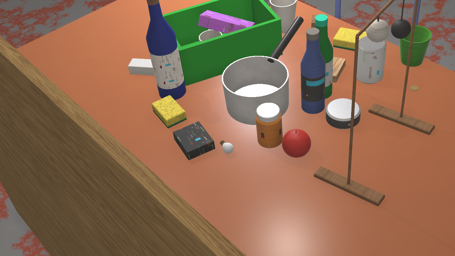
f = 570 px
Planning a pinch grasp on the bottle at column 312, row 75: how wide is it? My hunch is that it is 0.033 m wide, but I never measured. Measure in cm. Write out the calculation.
Distance from the camera ~ 138.4 cm
Opposite edges: (300, 70), (325, 70)
Apparent size = 325 - 300 = 25 px
True size = distance from the camera * apparent size / focal length = 138.4 * 25 / 570 = 6.1 cm
